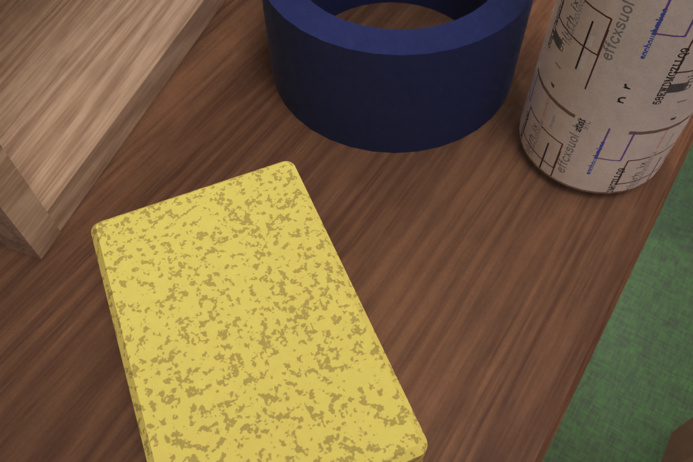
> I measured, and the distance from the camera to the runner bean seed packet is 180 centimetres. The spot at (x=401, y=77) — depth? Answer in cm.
22 centimetres, roughly.
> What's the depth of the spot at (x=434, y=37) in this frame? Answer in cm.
About 21 centimetres from the camera.
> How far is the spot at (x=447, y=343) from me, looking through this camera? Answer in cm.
About 21 centimetres.
